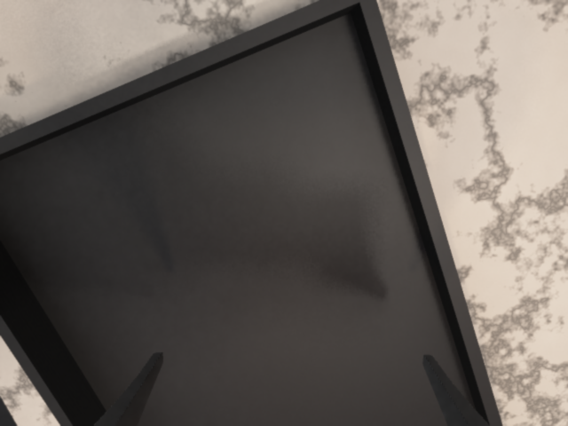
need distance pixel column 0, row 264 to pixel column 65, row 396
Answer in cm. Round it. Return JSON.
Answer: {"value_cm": 7}
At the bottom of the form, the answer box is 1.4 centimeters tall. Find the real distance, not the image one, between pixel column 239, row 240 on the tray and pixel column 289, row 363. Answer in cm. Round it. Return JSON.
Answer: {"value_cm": 7}
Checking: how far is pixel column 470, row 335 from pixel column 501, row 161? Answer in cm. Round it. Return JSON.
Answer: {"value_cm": 8}
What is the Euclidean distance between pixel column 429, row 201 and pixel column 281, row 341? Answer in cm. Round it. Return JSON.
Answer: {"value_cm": 10}
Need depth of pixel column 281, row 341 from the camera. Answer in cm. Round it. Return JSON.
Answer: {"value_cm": 22}
